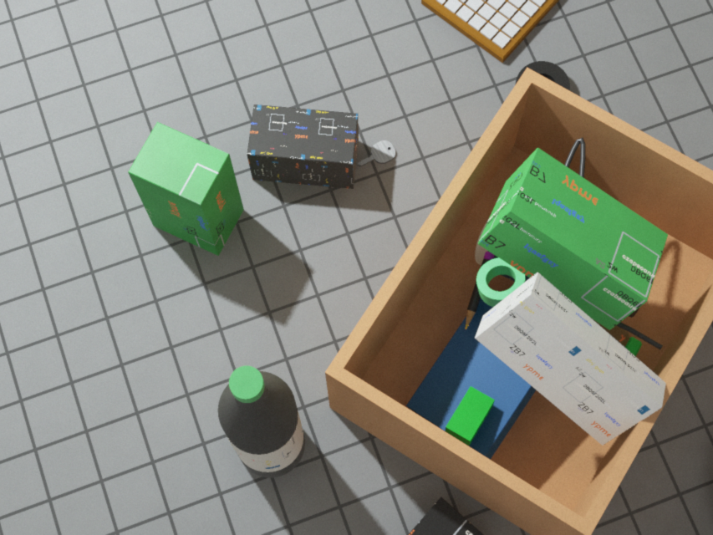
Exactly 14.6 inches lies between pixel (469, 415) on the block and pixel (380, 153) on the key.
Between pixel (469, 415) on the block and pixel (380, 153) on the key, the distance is 14.6 inches.
